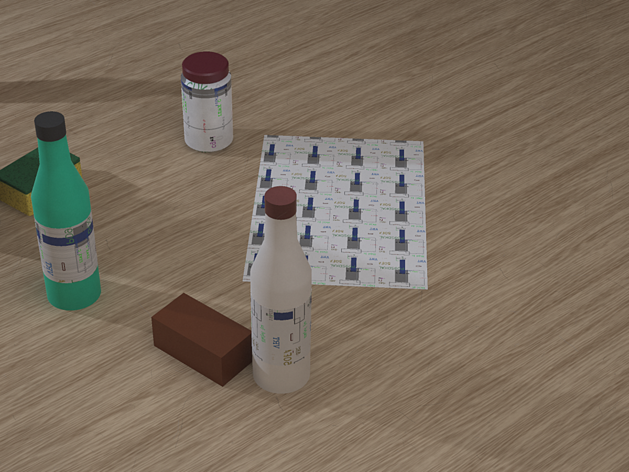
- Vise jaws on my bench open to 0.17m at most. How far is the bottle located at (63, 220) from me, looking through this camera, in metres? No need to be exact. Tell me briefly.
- Somewhere near 1.29m.
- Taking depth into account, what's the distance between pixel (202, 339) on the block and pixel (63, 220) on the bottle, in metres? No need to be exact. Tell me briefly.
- That's roughly 0.19m.
